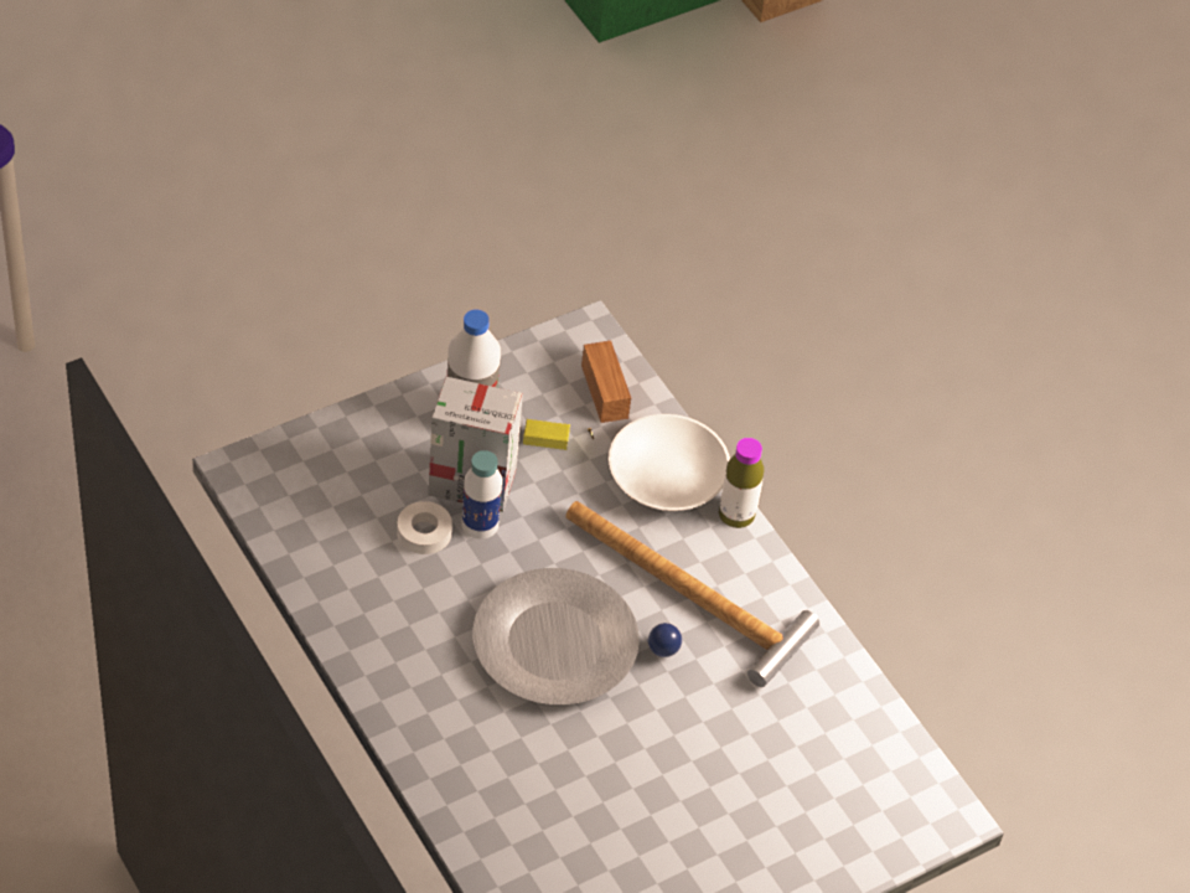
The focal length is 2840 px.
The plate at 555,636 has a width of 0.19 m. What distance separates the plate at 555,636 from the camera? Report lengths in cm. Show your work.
True size = 19.0 cm (your figure)
Edge pixels: (474, 636), (637, 636)
Apparent size = 637 − 474 = 163 px
Distance = focal length × true size ÷ apparent size = 2840 × 19.0 ÷ 163 = 331.0 cm
